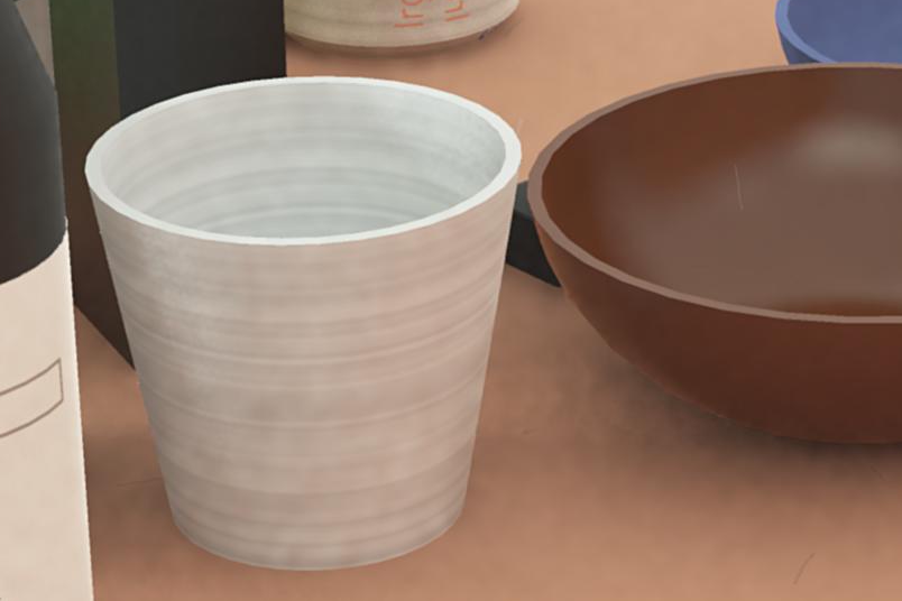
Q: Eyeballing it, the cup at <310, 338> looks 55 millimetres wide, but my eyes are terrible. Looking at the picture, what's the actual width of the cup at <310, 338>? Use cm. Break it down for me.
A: Depth ≈ 81.7 cm
Endpoints: (114, 289), (488, 350)
Size in the image = √((488 − 114)² + (350 − 289)²) = 379 px
Focal length ≈ 4100 px
Real size = depth × size in the image ÷ focal length = 81.7 × 379 ÷ 4100 = 7.6 cm
